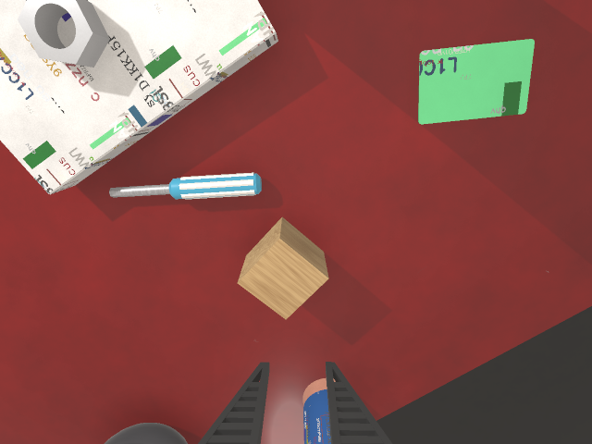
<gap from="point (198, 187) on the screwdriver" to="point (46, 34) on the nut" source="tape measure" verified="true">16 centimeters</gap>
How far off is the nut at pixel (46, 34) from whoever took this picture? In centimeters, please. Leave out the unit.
25.4
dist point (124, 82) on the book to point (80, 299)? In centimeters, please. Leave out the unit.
25.8
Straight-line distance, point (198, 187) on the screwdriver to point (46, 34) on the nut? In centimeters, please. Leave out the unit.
16
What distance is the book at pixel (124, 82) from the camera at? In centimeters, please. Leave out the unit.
27.8
